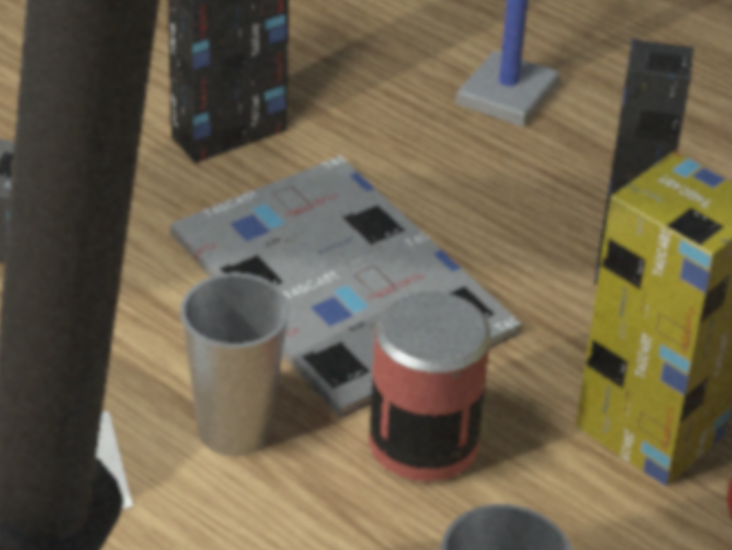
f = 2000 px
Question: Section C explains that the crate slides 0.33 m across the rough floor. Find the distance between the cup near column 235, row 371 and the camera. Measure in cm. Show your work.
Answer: Real size ≈ 12.1 cm
Edge pixels: (234, 275), (234, 454)
Apparent size = 454 − 275 = 179 px
Depth = focal length × real size ÷ apparent size = 2000 × 12.1 ÷ 179 = 135.2 cm
